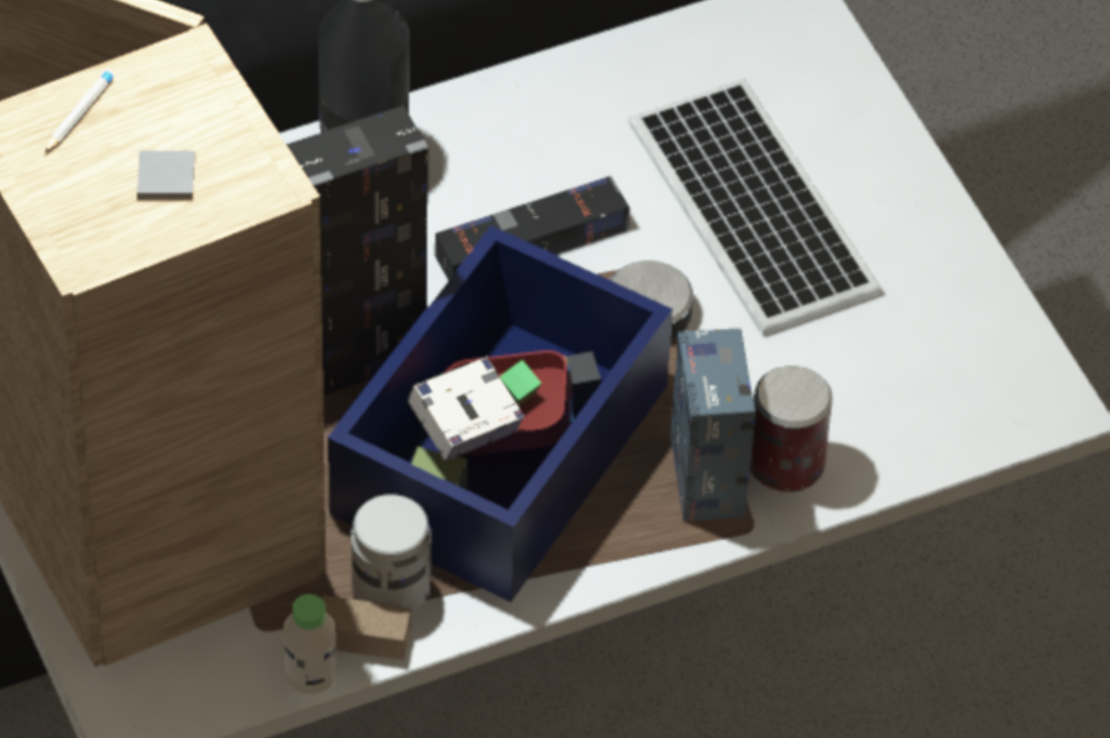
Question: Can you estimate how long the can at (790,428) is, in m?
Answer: 0.12 m.

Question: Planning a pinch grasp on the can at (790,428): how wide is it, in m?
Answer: 0.07 m.

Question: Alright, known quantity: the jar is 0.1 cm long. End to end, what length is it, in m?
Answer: 0.1 cm can't be right. It looks like about 0.1 m.

